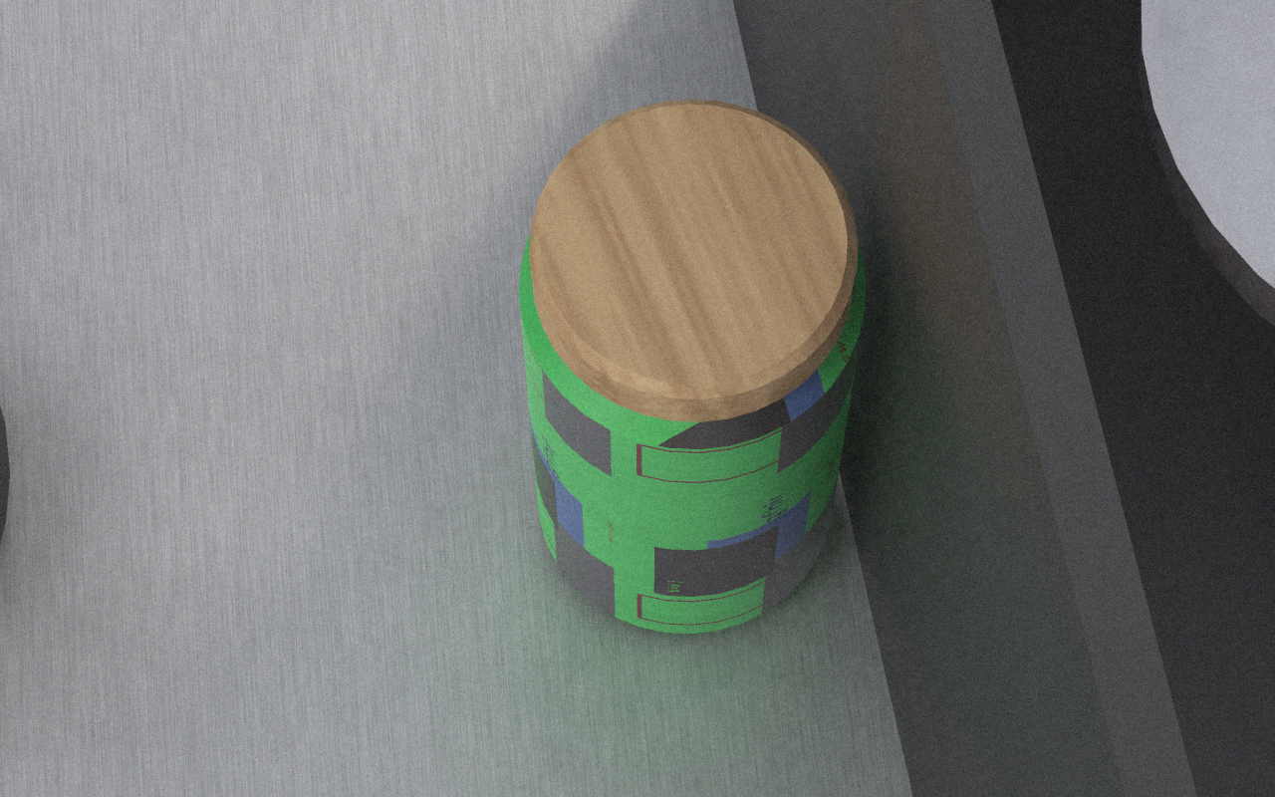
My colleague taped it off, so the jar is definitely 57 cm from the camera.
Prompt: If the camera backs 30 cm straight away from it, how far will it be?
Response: 87 cm

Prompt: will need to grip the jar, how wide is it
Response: ~6 cm

